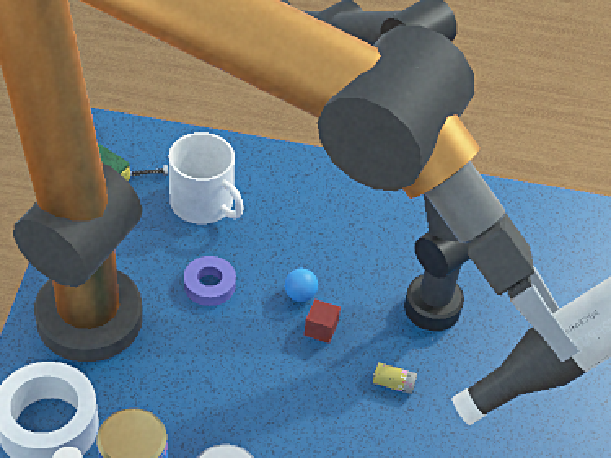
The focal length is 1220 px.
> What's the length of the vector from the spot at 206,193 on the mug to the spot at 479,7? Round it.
about 195 centimetres
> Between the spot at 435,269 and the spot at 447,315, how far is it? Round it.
about 9 centimetres
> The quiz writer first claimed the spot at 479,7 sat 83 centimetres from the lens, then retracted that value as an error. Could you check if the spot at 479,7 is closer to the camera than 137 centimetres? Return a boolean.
false
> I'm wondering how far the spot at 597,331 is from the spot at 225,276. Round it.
about 61 centimetres
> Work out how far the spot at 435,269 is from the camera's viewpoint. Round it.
about 146 centimetres
